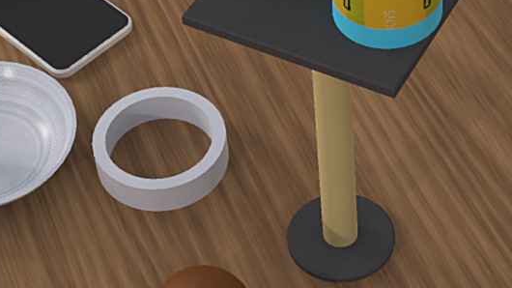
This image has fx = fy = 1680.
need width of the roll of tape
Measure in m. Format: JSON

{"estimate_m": 0.091}

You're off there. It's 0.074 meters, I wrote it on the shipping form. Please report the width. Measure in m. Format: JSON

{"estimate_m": 0.074}

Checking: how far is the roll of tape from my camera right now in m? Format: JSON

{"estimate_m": 0.929}

